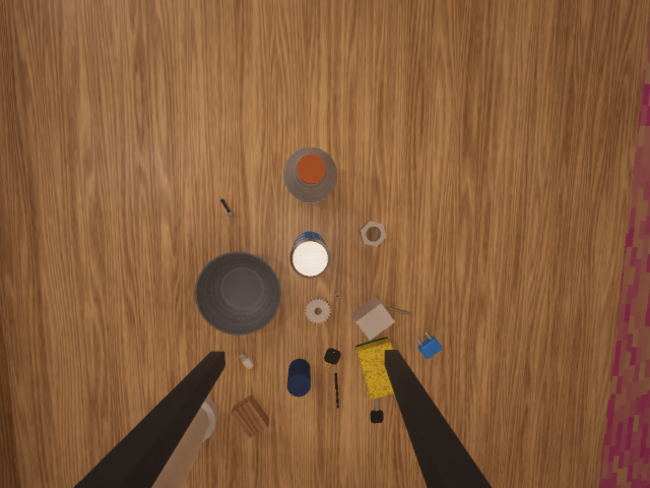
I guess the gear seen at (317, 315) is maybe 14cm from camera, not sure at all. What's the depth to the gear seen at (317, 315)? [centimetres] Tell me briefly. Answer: Close to 54.9cm.
